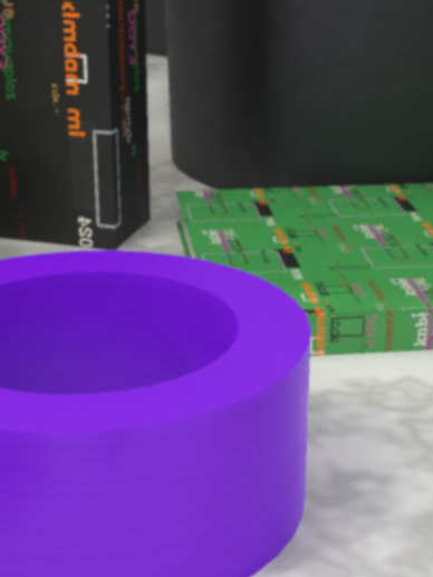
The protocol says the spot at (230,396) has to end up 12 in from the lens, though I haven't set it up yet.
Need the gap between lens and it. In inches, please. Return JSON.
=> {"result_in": 10.4}
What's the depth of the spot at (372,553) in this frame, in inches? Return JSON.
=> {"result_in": 11.5}
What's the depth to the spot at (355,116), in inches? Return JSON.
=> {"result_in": 20.8}
